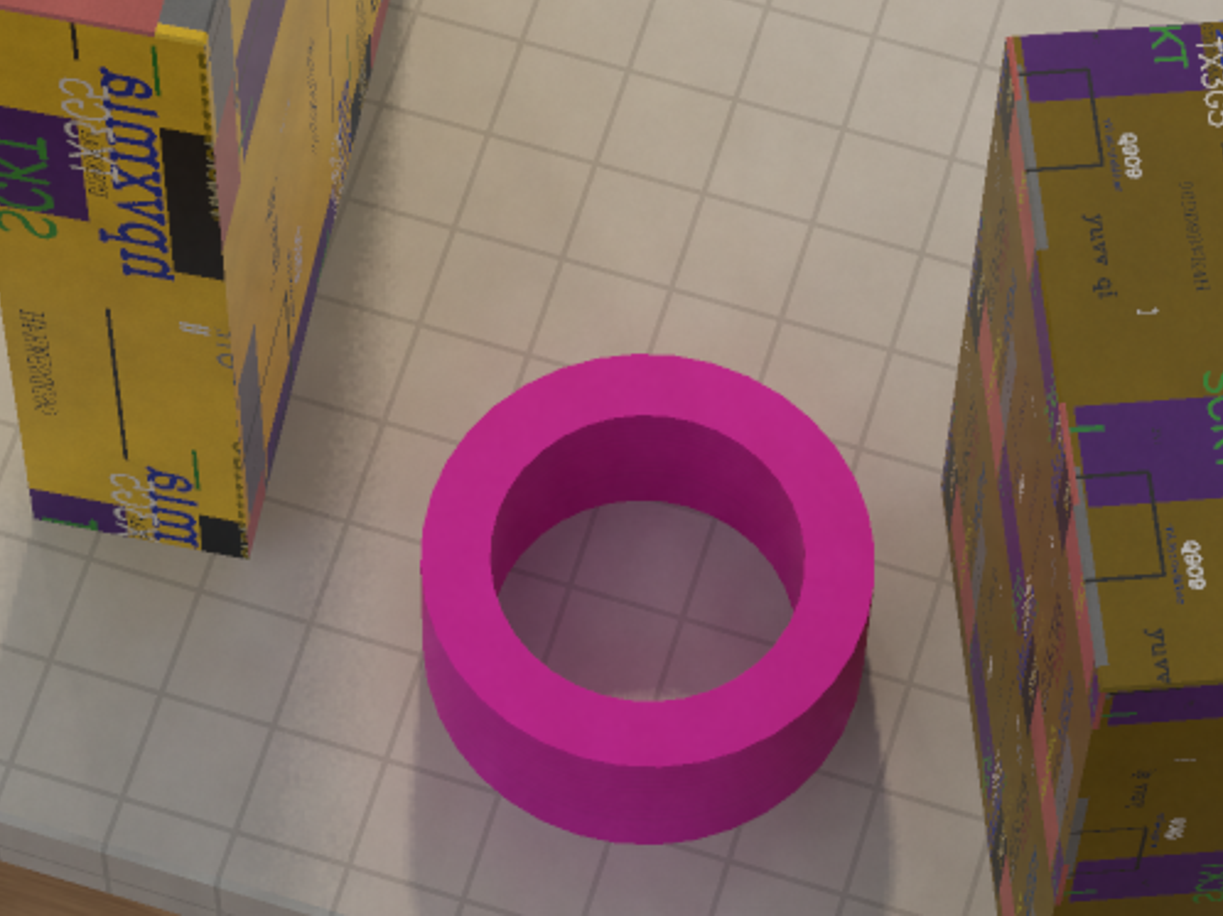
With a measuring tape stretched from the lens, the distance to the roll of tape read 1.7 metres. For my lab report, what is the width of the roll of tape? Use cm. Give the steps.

Distance from the camera = 170.0 cm (your figure)
Edges: (423, 599), (870, 599)
Apparent size = 870 − 423 = 447 px
Focal length ≈ 6000 px
Actual size = distance from the camera × apparent size / focal length = 170.0 × 447 / 6000 = 12.7 cm
